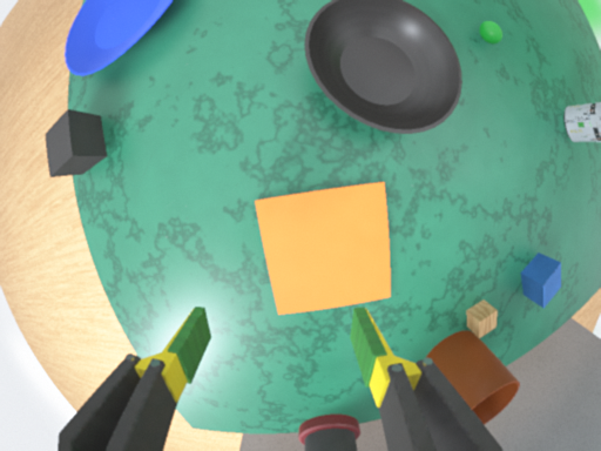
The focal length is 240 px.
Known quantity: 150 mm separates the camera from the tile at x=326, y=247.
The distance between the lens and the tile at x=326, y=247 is 150 mm.
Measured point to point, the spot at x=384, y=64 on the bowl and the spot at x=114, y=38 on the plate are 225 mm apart.
